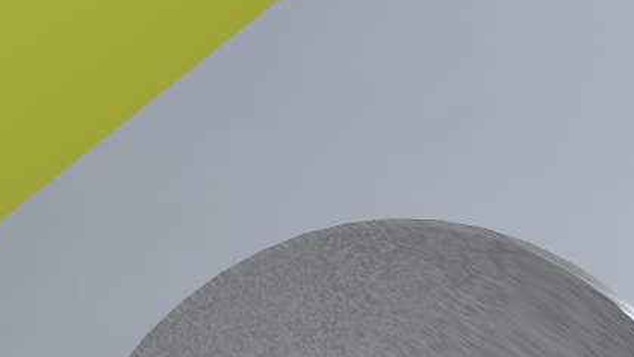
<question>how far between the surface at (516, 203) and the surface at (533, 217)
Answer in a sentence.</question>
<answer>It comes to 9 millimeters.</answer>
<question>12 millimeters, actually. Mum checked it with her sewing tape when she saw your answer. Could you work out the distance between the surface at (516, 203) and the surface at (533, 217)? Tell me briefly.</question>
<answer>From what you told me, 12 millimeters.</answer>
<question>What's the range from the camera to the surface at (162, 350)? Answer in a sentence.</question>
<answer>The camera is 249 millimeters from the surface at (162, 350).</answer>
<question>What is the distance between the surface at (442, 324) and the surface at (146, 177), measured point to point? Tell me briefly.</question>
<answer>Straight line: 218 millimeters.</answer>
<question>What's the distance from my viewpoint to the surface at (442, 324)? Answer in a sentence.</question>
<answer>That's 257 millimeters.</answer>
